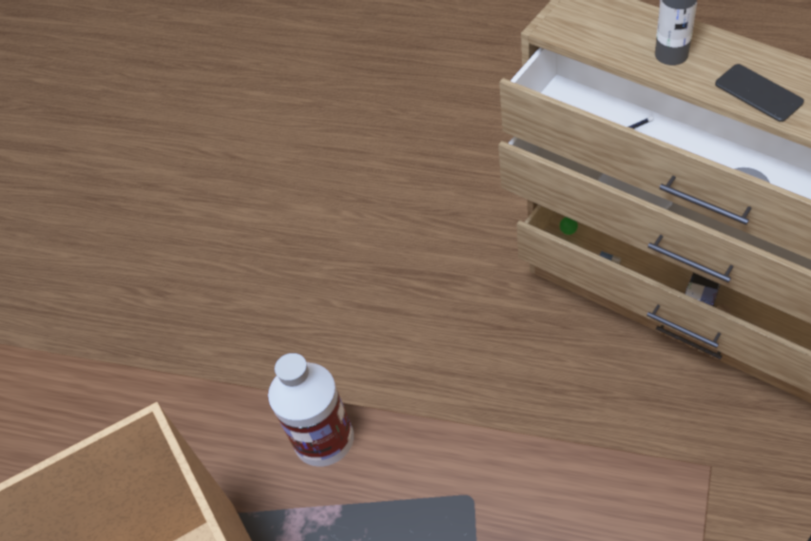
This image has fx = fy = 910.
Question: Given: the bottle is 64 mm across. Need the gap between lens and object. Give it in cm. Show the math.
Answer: Physical size = 6.4 cm (your figure)
Endpoints: (280, 423), (339, 394)
Size in the image = √((339 - 280)² + (423 - 394)²) = 66 px
Distance = focal length × physical size / size in the image = 910 × 6.4 / 66 = 88.2 cm
